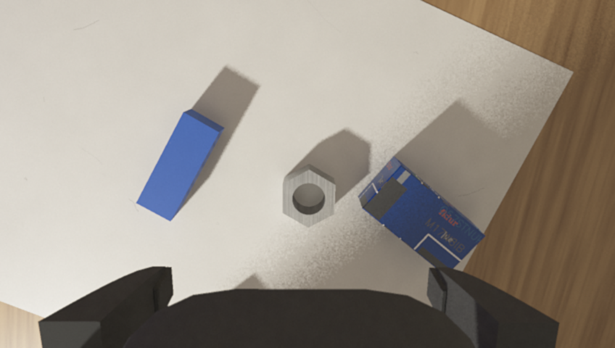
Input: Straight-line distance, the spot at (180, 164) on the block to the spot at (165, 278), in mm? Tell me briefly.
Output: Somewhere around 196 mm.
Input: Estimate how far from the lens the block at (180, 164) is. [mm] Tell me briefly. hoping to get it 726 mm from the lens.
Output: Approximately 341 mm.
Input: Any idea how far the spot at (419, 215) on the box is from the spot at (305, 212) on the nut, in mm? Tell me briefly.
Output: Just about 83 mm.
